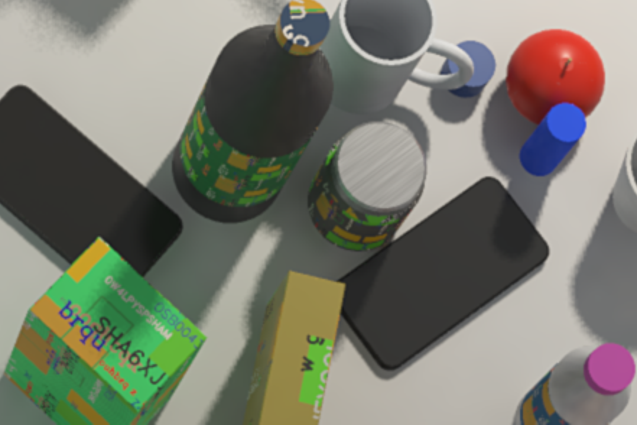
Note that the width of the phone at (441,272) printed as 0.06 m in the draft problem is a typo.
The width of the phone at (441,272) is 0.07 m.
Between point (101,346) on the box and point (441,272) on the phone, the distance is 0.31 m.
